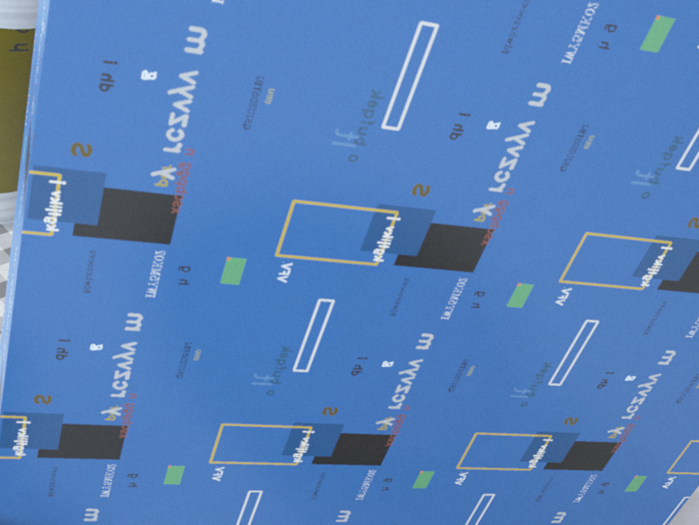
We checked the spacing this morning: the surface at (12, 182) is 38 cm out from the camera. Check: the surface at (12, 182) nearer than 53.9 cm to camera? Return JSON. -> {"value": true}
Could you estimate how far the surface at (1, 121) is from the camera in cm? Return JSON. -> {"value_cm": 36}
